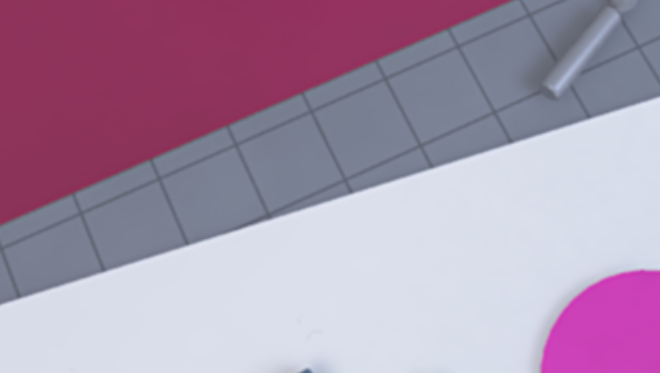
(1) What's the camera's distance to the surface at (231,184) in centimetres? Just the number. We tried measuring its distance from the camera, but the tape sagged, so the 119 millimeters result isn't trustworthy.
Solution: 47.1
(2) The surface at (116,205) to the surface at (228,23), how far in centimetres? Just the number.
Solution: 88.8
